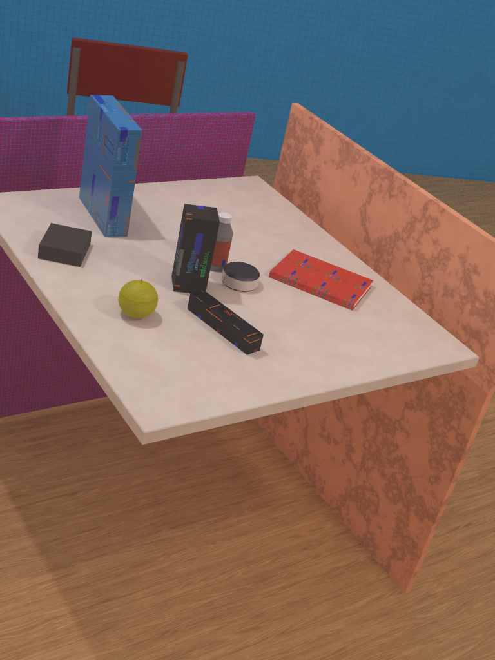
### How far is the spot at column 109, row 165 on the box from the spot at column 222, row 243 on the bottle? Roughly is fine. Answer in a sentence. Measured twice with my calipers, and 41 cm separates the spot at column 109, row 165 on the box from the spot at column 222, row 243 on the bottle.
It comes to 41 cm.

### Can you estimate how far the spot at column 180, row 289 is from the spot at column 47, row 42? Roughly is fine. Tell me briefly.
363 cm

